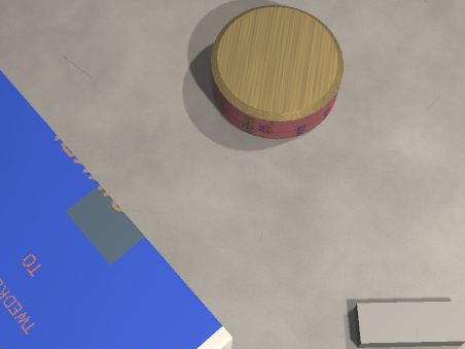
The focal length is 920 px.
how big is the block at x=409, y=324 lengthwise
Approx. 6.2 cm

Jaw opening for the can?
Approx. 8.3 cm

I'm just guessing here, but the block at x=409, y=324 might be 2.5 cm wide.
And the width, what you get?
Approx. 2.4 cm

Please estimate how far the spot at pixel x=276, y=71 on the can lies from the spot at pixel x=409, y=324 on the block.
Approx. 17 cm

